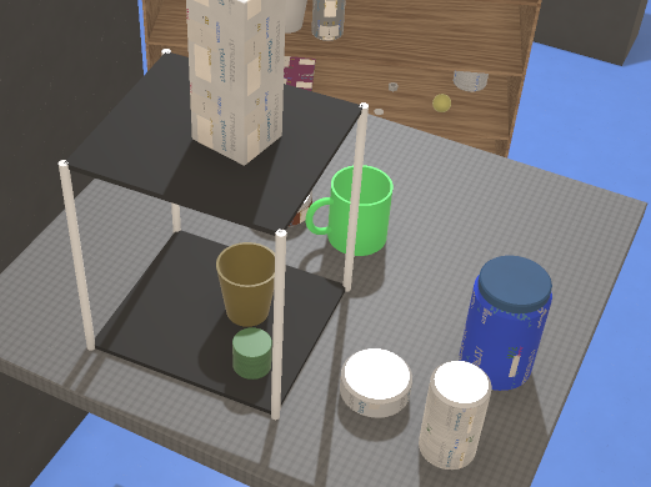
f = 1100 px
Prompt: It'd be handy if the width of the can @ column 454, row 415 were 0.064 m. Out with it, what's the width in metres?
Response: 0.063 m

